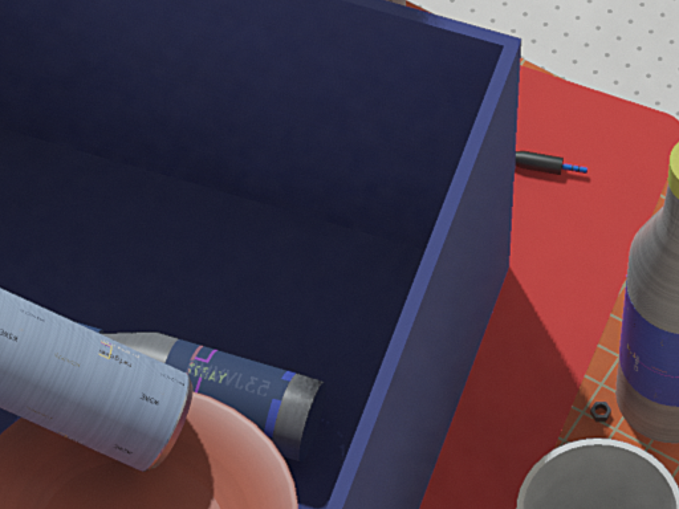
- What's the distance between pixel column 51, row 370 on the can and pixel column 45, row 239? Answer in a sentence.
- Pixel column 51, row 370 on the can and pixel column 45, row 239 are 0.2 m apart.
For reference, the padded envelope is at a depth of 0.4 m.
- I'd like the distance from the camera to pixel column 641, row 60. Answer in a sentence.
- Pixel column 641, row 60 has a depth from the camera of 3.4 m.
